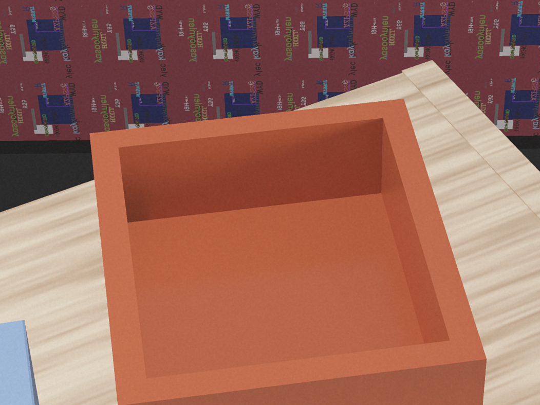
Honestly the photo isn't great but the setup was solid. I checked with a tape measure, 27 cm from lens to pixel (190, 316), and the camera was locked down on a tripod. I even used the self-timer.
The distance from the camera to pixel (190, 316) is 27 cm.
